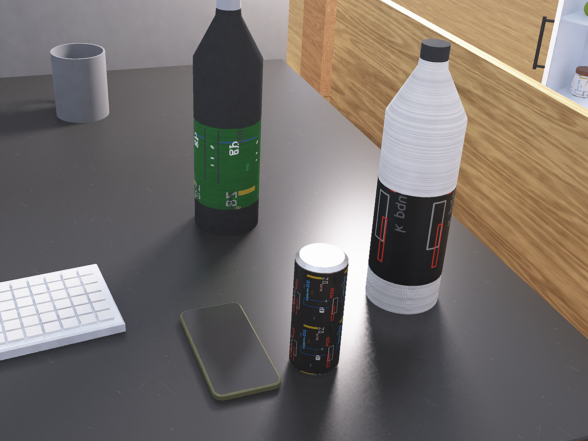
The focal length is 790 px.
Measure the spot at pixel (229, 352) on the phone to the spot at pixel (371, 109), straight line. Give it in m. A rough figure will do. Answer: 0.93 m
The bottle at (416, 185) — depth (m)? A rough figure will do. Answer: 0.84 m
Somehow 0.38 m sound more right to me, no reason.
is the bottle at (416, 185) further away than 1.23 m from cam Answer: no
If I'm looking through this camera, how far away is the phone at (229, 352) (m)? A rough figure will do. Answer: 0.84 m
